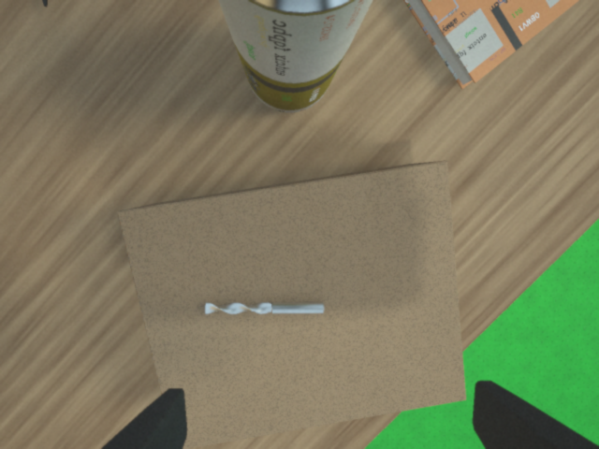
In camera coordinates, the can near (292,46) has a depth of 9.8 cm.
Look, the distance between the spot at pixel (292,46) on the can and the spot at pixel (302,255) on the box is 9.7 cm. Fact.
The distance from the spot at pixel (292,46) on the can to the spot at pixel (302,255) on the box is 9.7 cm.
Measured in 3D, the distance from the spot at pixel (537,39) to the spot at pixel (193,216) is 23.8 cm.
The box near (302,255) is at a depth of 16.4 cm.
